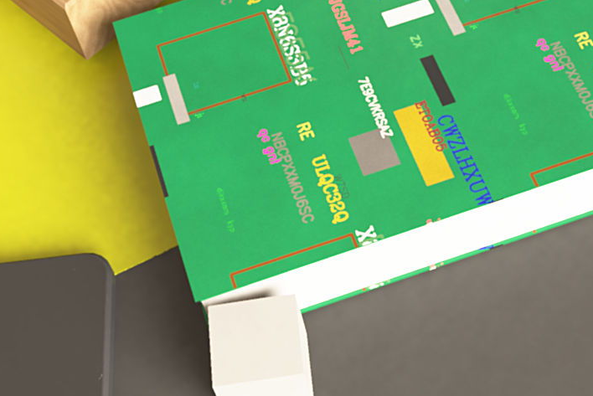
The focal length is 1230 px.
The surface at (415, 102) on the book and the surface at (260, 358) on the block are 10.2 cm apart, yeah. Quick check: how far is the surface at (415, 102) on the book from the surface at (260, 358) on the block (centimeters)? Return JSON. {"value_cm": 10.2}
